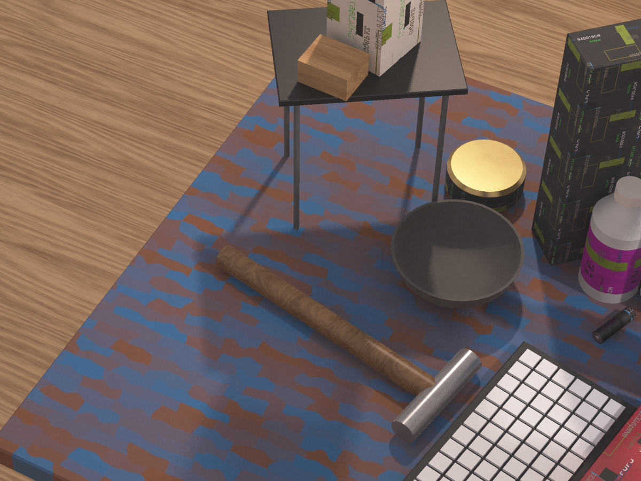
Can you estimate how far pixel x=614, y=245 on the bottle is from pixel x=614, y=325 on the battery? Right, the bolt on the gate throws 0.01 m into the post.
0.08 m
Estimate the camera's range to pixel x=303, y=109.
1.72 m
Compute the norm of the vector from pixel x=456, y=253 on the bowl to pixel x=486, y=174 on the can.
0.1 m
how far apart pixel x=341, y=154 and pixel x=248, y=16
1.11 m
